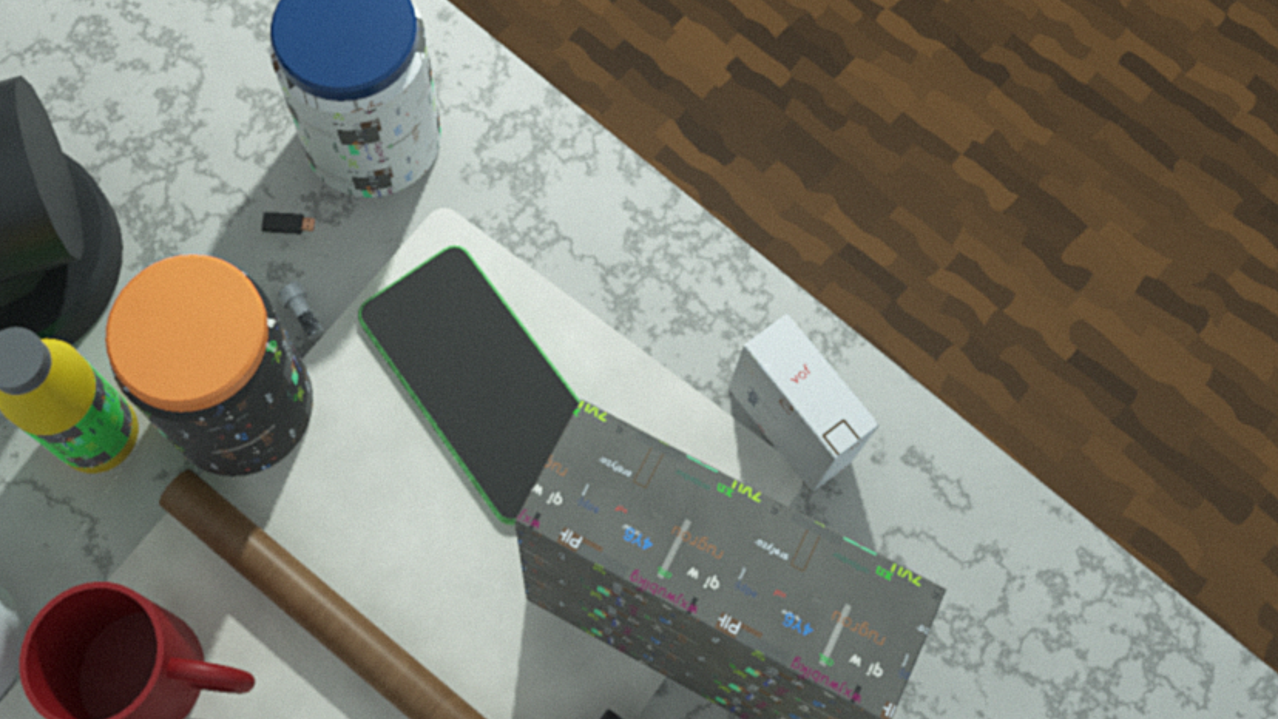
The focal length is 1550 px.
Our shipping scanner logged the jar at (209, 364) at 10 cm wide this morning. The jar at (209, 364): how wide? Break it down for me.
Physical size ≈ 10.0 cm, as given
Answer: 10.0 cm
